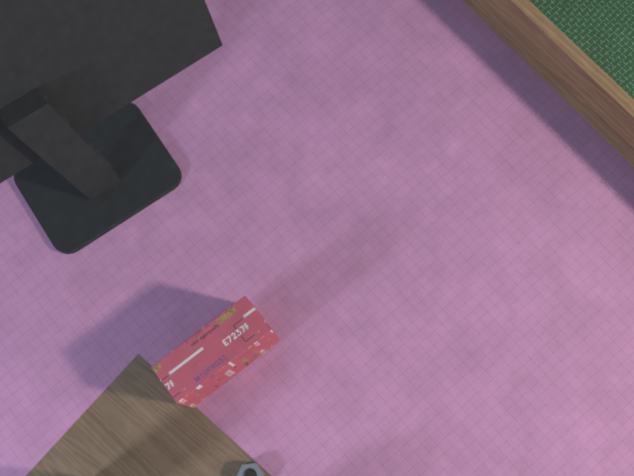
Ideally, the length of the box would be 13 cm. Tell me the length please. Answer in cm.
~15.7 centimeters
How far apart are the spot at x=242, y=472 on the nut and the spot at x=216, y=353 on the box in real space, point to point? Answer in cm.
~17.4 centimeters
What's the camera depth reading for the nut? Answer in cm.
~108.6 centimeters
